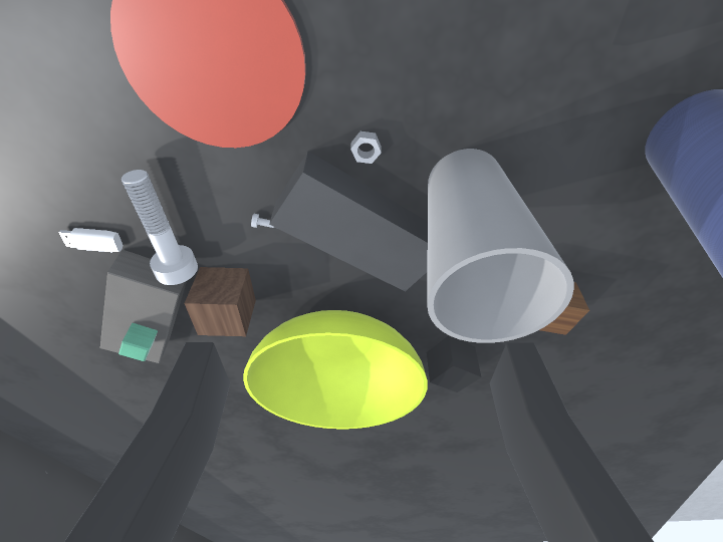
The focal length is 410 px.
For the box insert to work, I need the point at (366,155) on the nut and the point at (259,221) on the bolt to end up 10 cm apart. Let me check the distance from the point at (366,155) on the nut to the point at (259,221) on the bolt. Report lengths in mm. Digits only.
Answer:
90
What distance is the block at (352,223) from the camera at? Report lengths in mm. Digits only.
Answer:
265
